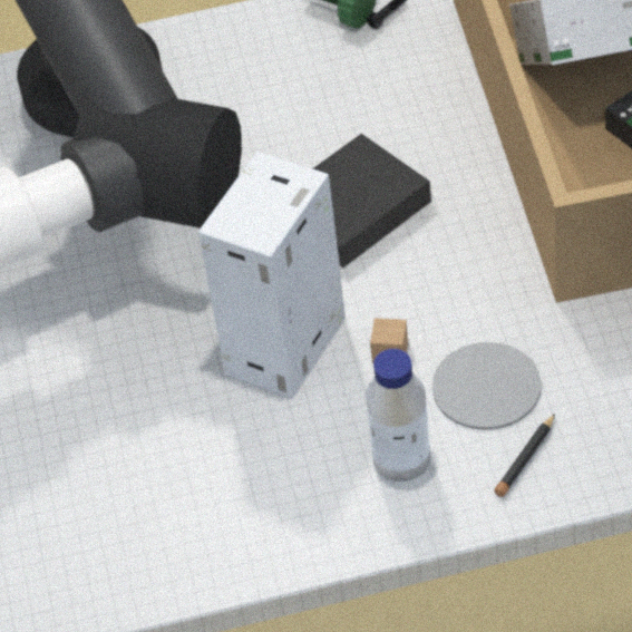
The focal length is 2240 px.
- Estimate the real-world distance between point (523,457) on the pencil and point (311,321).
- approximately 0.21 m
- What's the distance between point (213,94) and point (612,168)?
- approximately 0.39 m
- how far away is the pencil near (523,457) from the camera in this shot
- approximately 1.8 m
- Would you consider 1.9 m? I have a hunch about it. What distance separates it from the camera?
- approximately 1.8 m
